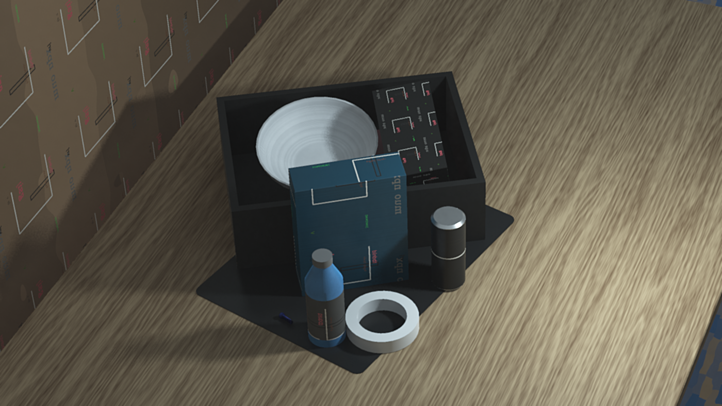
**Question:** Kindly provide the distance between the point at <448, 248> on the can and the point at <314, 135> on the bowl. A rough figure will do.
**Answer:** 35 cm

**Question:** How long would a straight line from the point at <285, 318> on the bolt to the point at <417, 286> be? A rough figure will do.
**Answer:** 22 cm

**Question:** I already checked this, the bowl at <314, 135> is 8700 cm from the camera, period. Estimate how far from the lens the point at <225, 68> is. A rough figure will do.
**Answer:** 354 cm

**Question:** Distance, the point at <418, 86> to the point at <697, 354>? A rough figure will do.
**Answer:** 62 cm

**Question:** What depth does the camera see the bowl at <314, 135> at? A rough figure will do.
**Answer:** 8700 cm can't be right. It looks like about 300 cm.

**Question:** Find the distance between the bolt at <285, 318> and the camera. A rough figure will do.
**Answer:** 281 cm

